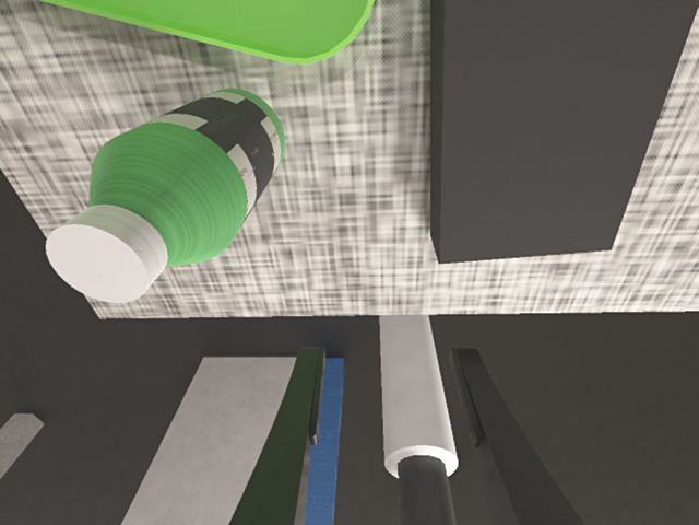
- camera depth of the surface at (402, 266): 27.7 centimetres.
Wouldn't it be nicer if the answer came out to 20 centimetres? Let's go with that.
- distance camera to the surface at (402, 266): 27.7 centimetres.
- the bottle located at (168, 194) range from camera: 12 centimetres.
